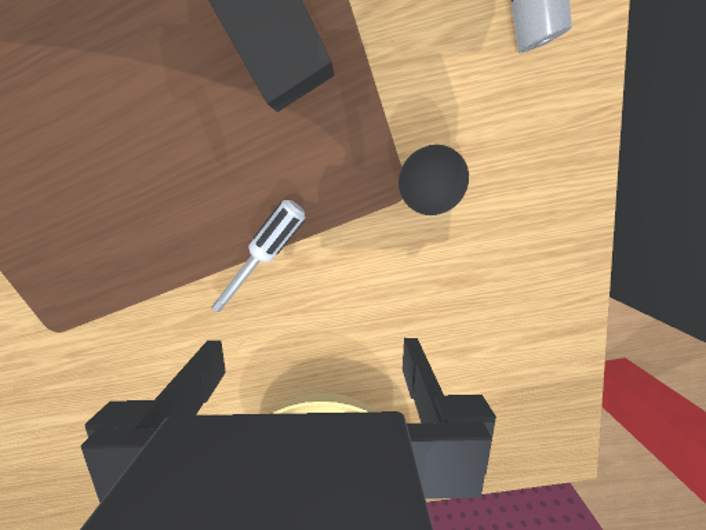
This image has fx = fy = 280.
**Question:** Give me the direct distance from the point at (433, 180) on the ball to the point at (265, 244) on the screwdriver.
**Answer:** 11.7 cm

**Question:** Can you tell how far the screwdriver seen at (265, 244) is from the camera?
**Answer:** 19.3 cm

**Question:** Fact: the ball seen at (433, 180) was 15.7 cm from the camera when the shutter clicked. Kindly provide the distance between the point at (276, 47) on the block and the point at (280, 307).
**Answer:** 17.4 cm

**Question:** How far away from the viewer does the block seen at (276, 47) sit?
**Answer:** 15.4 cm

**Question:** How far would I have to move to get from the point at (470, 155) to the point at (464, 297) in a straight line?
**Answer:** 10.8 cm

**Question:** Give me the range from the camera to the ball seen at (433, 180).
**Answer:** 15.7 cm

